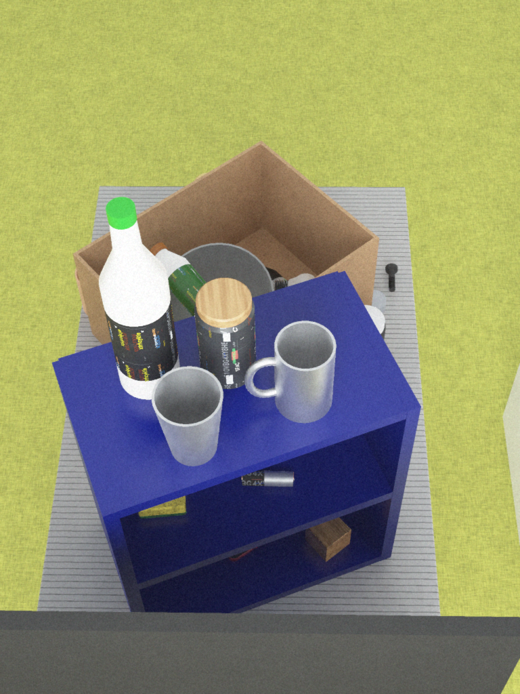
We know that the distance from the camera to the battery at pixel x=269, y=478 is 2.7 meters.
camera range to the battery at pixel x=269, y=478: 2.7 meters.
